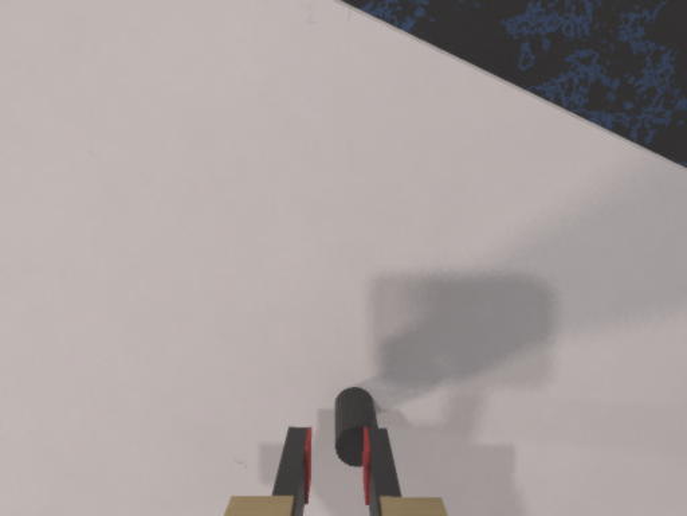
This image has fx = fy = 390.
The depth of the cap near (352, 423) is 0.16 meters.
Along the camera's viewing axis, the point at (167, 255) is 0.17 meters out.
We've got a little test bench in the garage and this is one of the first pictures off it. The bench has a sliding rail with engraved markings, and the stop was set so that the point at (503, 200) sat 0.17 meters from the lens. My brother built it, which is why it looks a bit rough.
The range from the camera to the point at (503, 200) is 0.17 meters.
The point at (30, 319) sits 0.17 meters from the camera.
